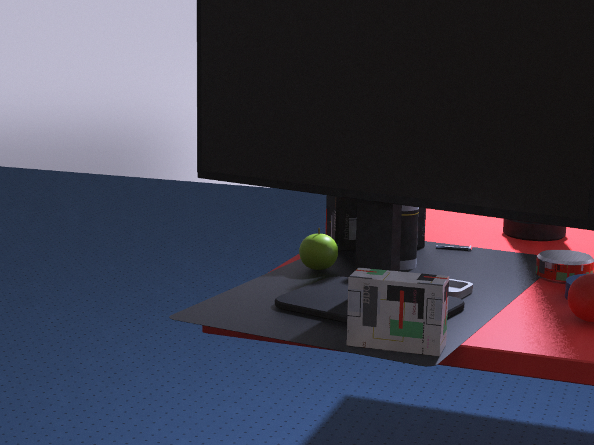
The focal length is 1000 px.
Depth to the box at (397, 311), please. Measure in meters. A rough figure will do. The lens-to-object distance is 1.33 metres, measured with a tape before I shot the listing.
1.33 metres.
